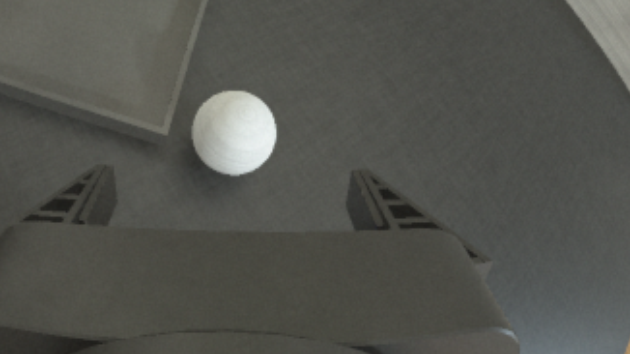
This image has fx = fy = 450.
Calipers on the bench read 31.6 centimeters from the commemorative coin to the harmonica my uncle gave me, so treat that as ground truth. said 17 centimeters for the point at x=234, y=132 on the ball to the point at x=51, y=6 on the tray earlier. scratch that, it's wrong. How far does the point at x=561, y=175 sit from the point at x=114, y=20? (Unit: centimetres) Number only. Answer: 36.9
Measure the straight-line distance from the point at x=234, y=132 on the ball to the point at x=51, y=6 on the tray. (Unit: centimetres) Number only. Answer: 13.2
